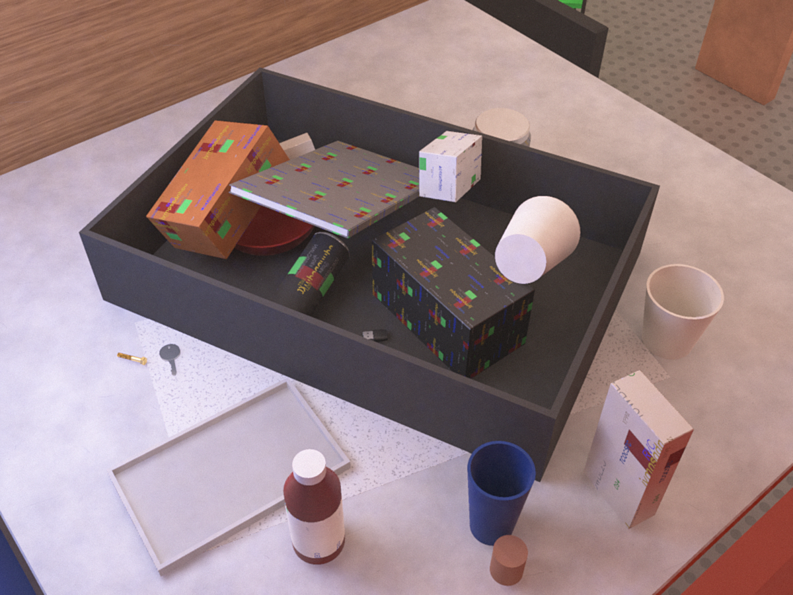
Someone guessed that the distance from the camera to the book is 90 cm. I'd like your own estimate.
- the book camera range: 107.4 cm
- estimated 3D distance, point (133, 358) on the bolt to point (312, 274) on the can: 23.9 cm
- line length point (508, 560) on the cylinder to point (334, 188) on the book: 49.5 cm
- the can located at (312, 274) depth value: 105.7 cm
